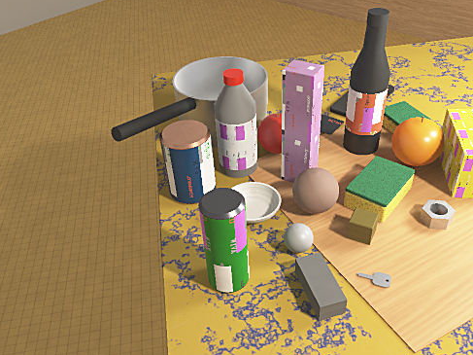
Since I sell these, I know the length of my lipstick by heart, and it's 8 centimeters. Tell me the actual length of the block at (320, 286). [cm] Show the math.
Distance from the camera ≈ 58.6 cm
Edge pixels: (306, 256), (335, 315)
Size in the image = sqrt((335 - 306)^2 + (315 - 256)^2) = 66 px
Focal length ≈ 480 px
Real size = distance from the camera * size in the image / focal length = 58.6 * 66 / 480 = 8.1 cm
